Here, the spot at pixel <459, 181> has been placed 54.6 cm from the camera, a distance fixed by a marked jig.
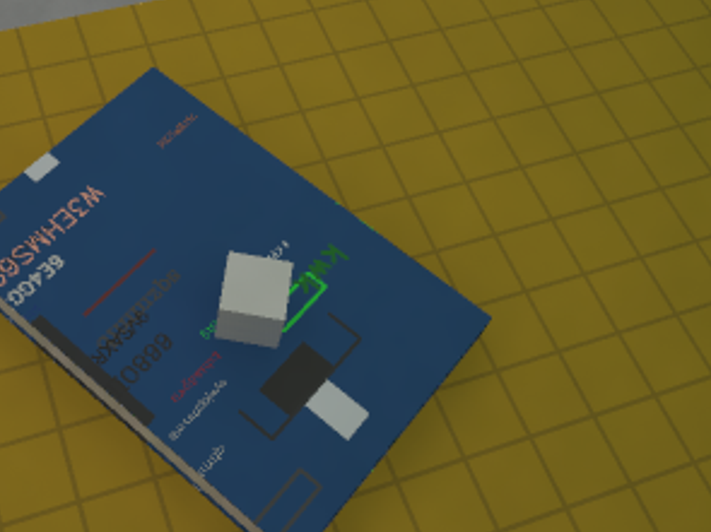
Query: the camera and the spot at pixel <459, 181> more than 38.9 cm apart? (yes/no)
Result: yes
